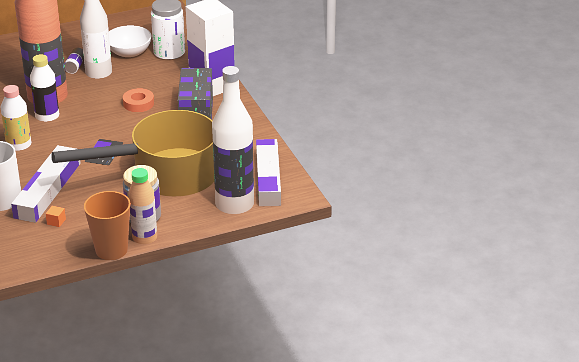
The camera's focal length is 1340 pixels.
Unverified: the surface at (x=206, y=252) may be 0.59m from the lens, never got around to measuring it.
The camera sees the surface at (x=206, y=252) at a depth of 3.56m.
